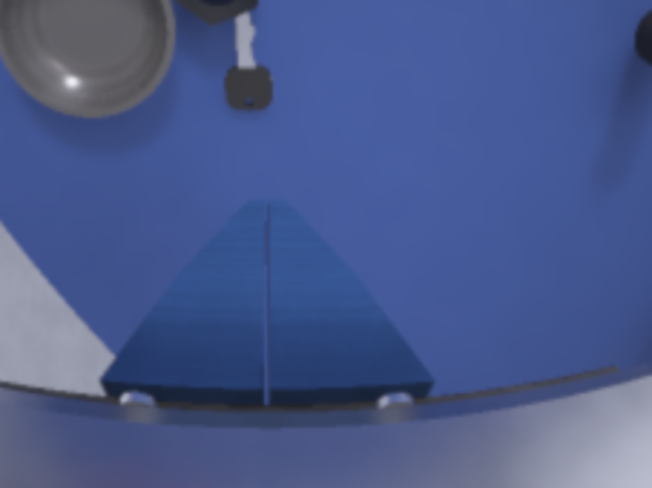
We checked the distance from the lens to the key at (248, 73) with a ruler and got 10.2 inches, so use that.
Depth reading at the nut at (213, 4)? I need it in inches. ~8.5 inches
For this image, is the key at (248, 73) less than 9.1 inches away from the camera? Nope
